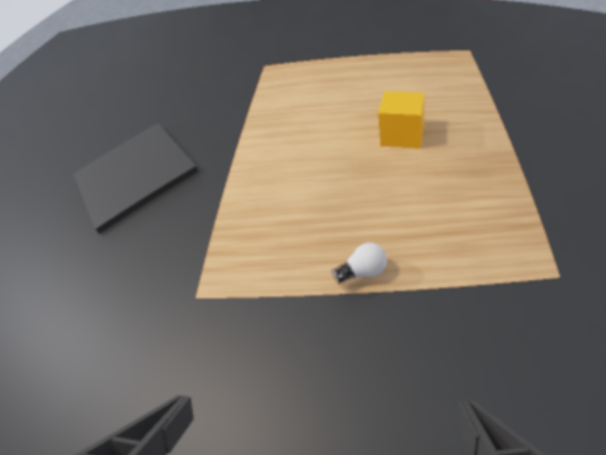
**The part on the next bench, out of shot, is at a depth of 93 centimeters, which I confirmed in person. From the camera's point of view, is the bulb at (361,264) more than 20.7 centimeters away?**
yes

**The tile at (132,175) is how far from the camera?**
Roughly 41 centimeters from the viewpoint.

